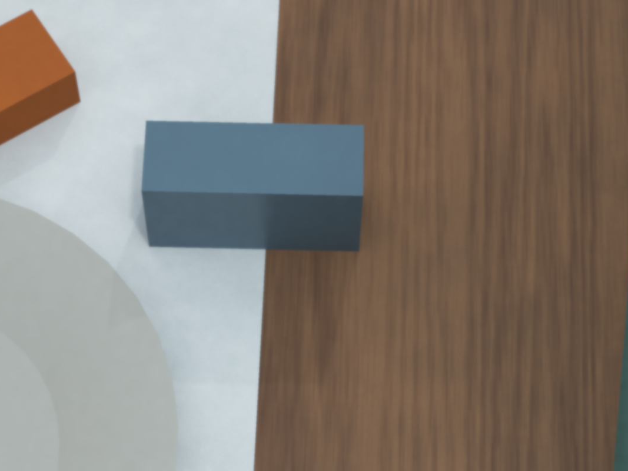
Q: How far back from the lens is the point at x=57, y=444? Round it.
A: 79 cm
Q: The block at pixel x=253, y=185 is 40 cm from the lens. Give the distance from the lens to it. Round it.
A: 40 cm
